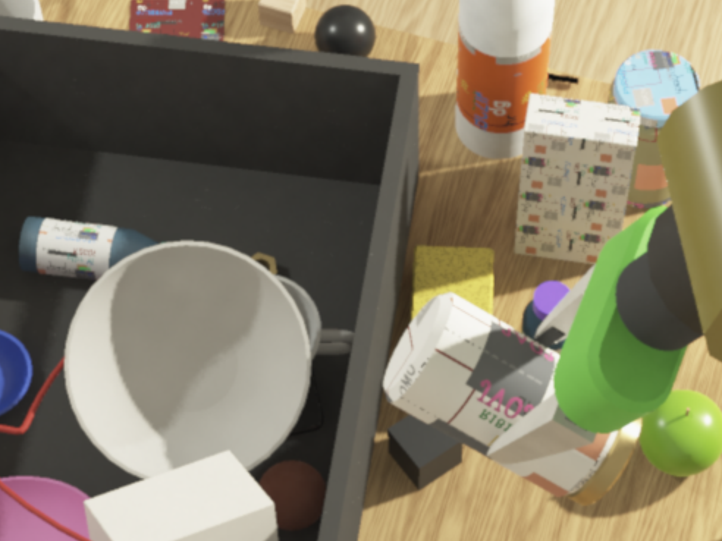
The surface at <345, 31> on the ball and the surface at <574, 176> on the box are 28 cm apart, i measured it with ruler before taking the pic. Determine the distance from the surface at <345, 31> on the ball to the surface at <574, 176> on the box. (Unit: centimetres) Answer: 28 cm.
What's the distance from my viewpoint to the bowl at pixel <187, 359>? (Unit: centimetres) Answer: 166 cm.
